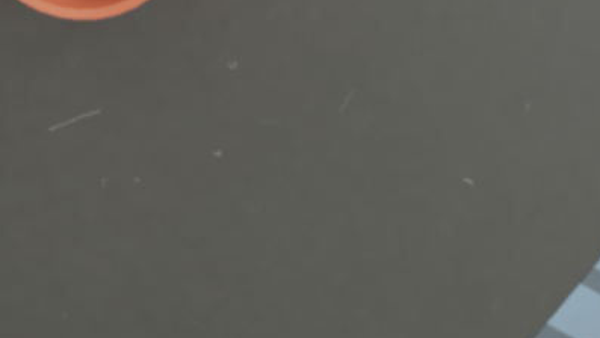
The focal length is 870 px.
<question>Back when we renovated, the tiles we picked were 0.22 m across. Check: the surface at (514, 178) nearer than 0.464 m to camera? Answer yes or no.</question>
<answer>Yes</answer>
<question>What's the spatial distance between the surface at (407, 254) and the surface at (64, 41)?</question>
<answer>0.173 m</answer>
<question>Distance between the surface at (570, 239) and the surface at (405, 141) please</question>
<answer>0.087 m</answer>
